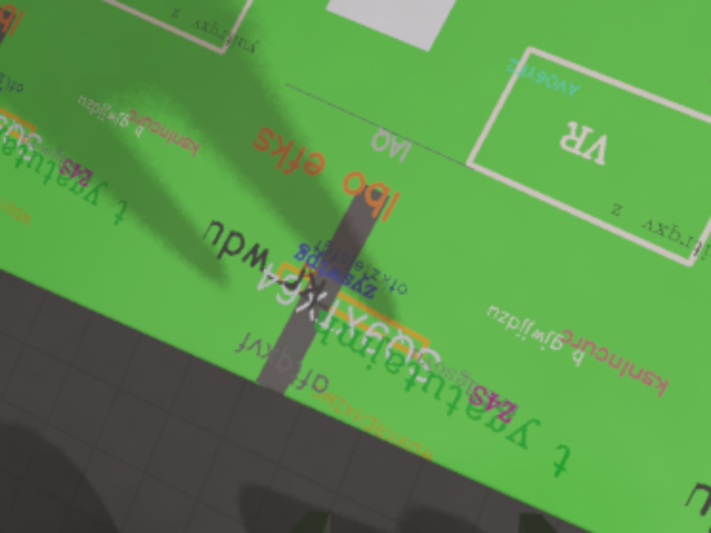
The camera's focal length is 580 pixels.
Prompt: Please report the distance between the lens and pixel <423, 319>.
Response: 16.6 centimetres

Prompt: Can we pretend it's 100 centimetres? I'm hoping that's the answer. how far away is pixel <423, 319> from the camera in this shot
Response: 16.6 centimetres

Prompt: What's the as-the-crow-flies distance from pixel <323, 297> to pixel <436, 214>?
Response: 4.2 centimetres

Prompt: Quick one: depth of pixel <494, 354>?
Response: 15.7 centimetres

